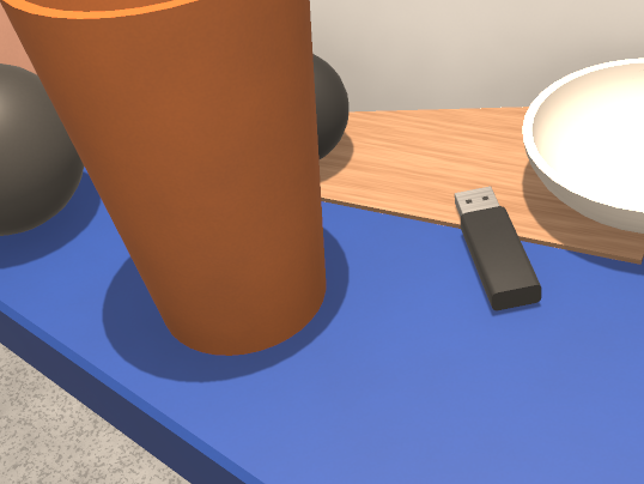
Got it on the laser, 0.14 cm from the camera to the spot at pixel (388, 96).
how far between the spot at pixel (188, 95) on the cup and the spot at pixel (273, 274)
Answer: 6.4 cm
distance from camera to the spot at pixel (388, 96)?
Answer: 0.14 cm can't be right. It looks like about 34.5 cm.
